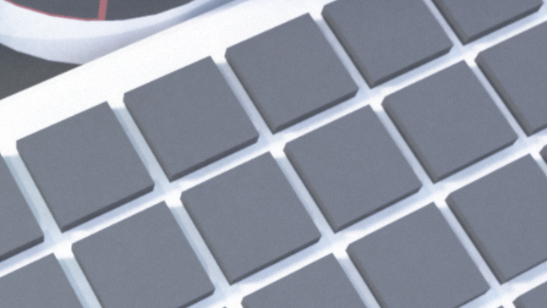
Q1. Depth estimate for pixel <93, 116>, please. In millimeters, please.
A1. 209 mm

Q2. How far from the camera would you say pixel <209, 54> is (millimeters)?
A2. 221 mm

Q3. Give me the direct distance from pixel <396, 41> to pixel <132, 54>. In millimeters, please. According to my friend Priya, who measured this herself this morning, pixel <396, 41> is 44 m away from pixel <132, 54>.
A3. It looks closer to 44 mm, so I'd double-check that 44 m.

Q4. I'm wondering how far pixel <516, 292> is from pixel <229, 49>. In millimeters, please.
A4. 59 mm

